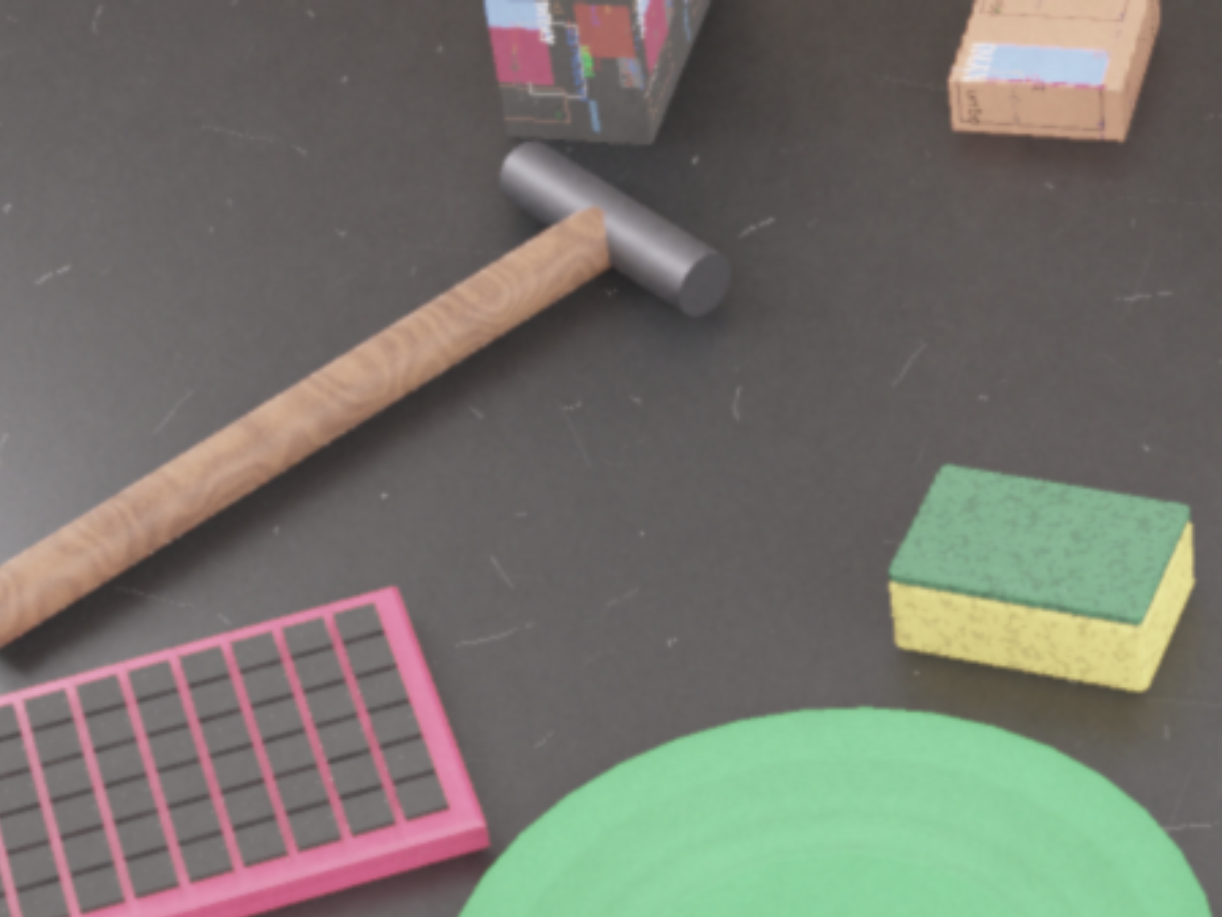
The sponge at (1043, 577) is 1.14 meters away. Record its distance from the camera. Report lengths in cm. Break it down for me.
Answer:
Depth = 114.0 cm, as given
There's nothing to calculate: the depth is 114.0 cm.
